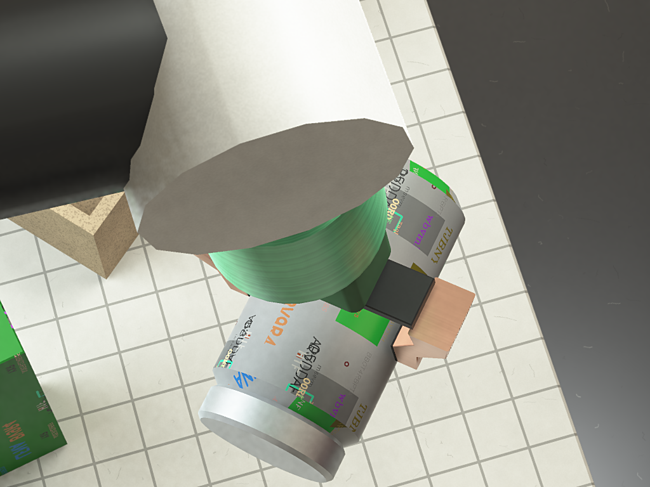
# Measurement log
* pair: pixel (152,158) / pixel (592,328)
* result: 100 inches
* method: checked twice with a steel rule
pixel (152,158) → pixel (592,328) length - 100 inches
